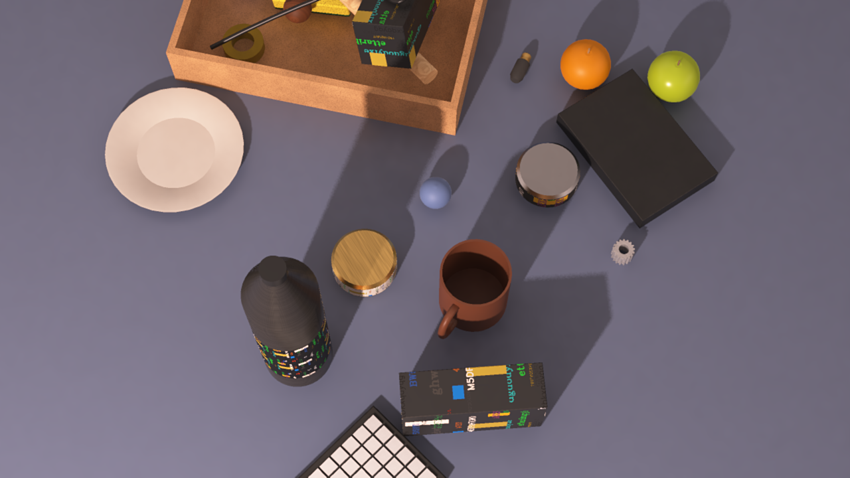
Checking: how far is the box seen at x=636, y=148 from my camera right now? About 1.74m from the camera.
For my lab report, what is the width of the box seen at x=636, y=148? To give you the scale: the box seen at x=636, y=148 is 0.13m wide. From what you told me, 0.13m.
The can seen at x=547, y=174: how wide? 0.08m wide.
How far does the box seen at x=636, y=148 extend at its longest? 0.19m end to end.
